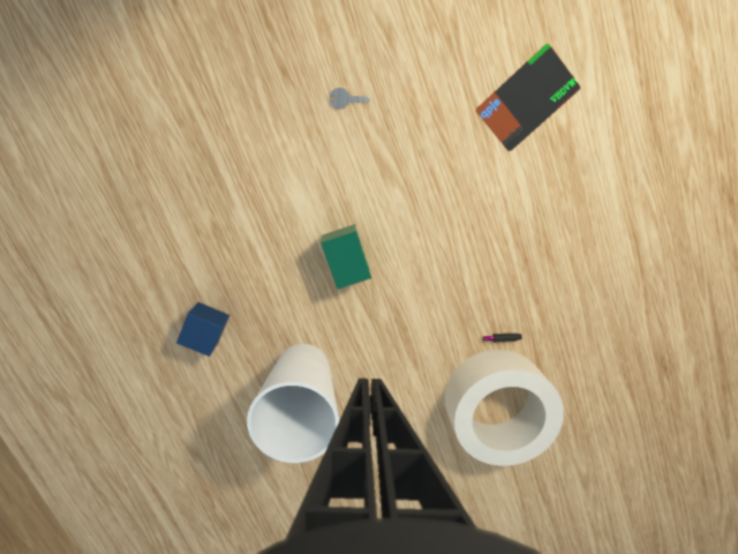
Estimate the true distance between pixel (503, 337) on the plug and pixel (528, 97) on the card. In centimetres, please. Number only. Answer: 24.1
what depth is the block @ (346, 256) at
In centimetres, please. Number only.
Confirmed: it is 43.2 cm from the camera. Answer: 43.2
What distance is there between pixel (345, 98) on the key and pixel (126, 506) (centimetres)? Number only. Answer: 53.4
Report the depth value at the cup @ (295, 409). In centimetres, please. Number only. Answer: 47.9
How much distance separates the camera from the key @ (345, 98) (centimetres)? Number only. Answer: 43.1
